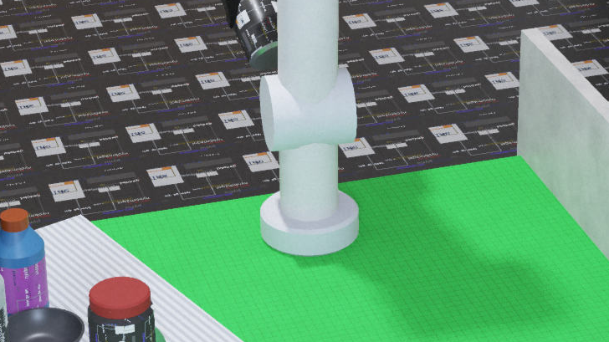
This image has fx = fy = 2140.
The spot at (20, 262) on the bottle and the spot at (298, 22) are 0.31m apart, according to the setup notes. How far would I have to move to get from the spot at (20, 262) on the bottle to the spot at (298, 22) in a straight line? That's given as 0.31m.
